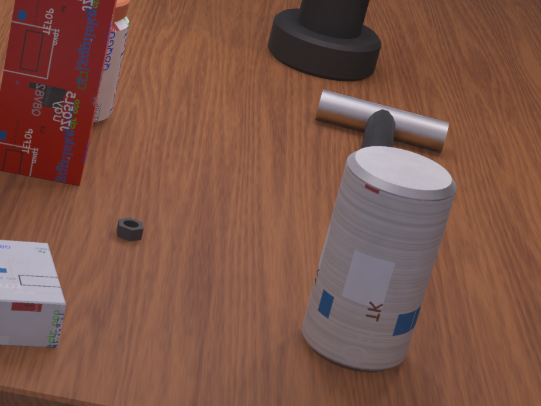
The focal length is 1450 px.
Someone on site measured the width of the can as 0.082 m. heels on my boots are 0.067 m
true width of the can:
0.082 m.
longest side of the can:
0.17 m.
